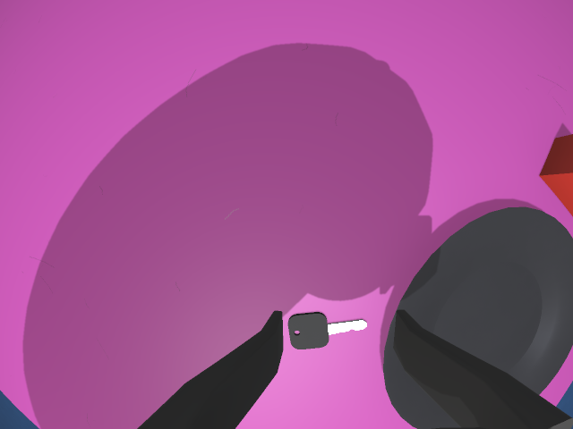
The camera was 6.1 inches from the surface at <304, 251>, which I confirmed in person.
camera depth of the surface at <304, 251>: 6.1 inches.
